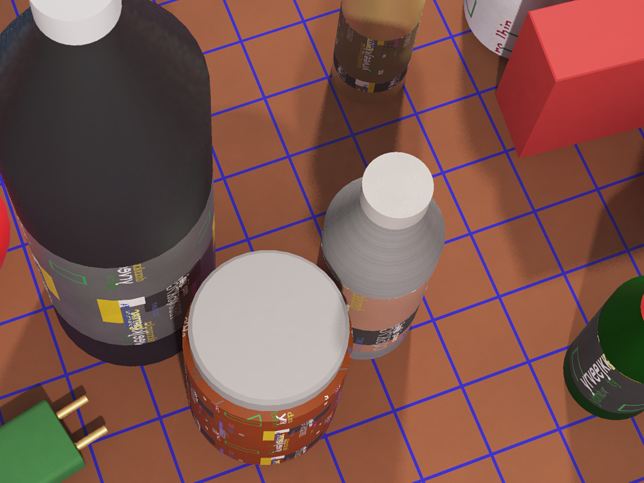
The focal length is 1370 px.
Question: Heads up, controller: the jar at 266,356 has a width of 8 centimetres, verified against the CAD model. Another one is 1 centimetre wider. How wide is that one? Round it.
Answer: 9 centimetres.

